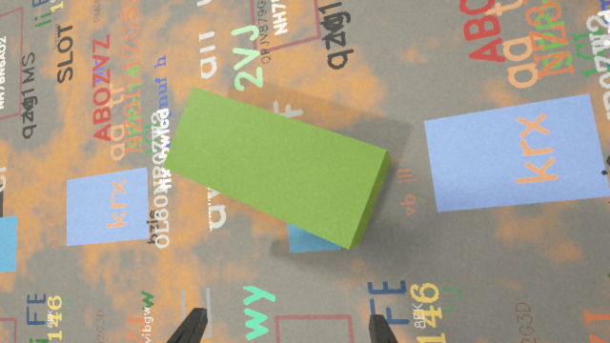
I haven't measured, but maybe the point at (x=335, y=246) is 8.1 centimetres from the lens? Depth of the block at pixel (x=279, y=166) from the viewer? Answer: 14.7 centimetres
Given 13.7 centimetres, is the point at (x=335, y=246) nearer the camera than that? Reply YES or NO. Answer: NO
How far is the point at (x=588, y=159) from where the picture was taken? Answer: 13.6 centimetres
